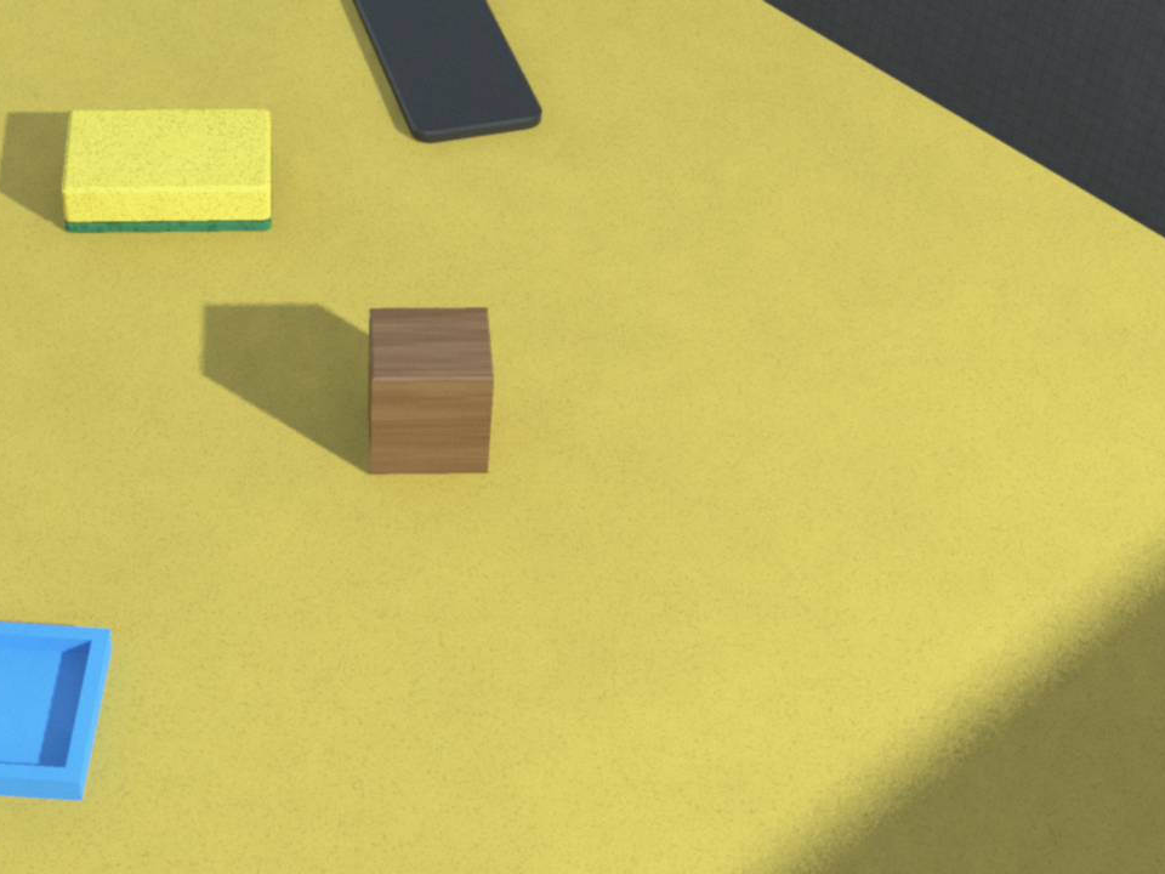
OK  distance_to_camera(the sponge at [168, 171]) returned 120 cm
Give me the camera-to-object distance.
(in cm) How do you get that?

Depth = 120.0 cm, as given
So the depth is 120.0 cm.
